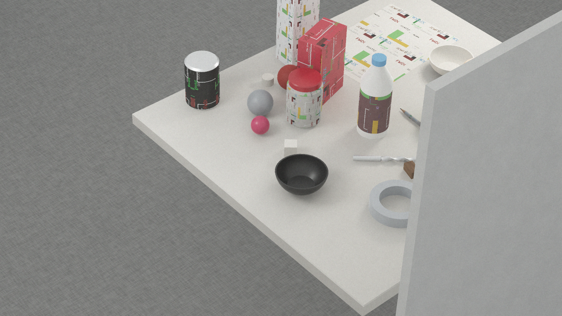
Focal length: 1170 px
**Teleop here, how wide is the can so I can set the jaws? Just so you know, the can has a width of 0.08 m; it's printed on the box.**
Measured across, the can comes to 0.08 m.

